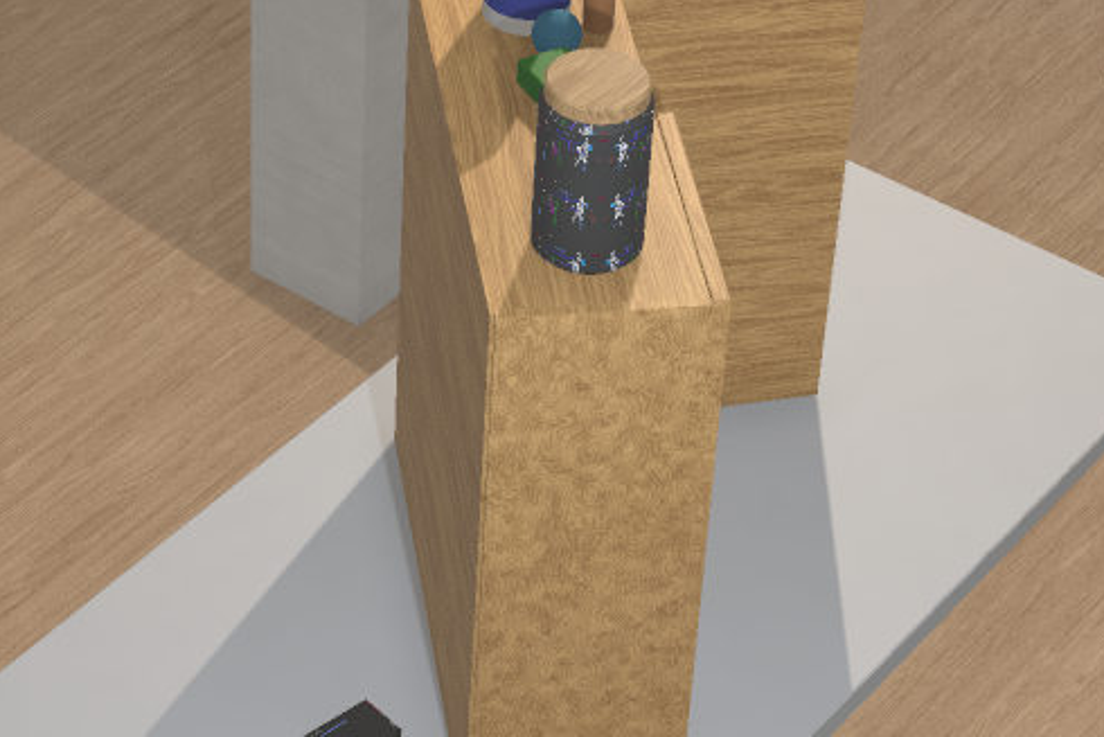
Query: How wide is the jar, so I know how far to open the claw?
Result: 0.08 m
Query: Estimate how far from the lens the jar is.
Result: 2.59 m
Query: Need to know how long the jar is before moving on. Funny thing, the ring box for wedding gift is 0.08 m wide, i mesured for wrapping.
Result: 0.16 m
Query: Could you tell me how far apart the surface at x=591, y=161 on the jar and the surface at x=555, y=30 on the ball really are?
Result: 0.28 m
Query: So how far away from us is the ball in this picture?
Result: 2.84 m
